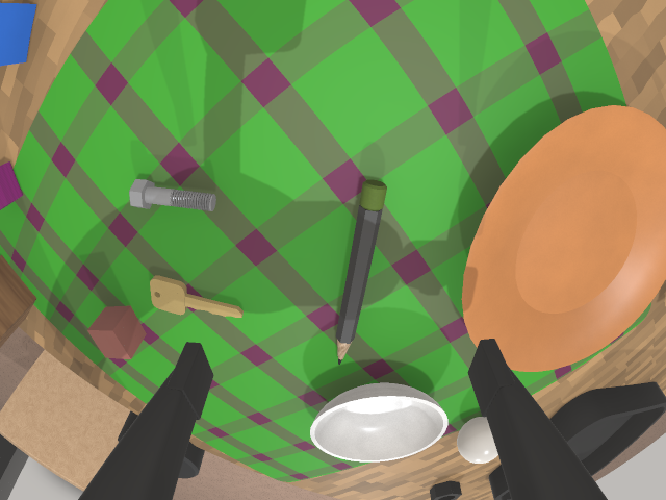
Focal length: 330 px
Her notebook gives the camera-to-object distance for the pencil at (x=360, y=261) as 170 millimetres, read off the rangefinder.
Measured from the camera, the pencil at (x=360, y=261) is 170 millimetres away.
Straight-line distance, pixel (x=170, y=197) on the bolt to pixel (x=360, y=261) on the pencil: 104 millimetres.
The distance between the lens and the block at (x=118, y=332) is 187 millimetres.
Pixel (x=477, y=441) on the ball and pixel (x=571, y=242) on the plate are 180 millimetres apart.
